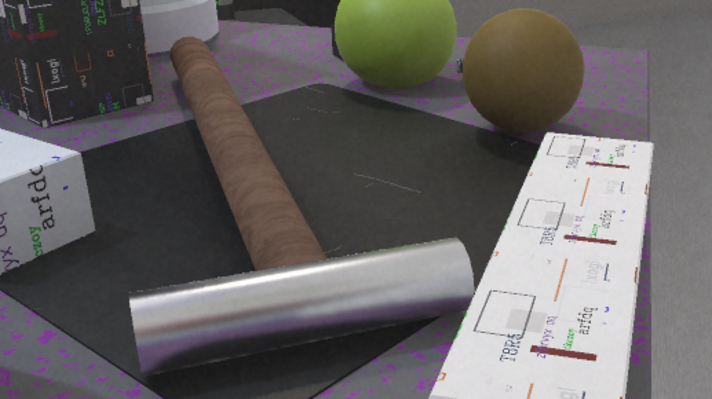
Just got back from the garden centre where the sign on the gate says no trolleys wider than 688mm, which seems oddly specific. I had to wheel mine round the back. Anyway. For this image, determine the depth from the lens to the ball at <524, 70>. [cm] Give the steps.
Physical size: about 6.3 cm
Opposite edges: (463, 70), (583, 70)
Apparent size = 583 - 463 = 120 px
Focal length: about 870 px
Depth = focal length * physical size / apparent size = 870 * 6.3 / 120 = 45.7 cm
